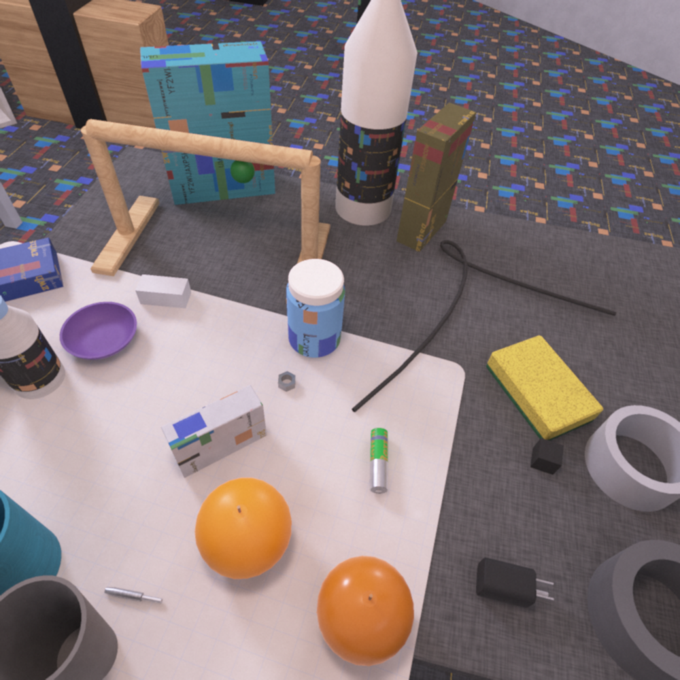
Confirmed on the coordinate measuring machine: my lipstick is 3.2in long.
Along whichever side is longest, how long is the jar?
4.6in

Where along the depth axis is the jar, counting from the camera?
21.2in

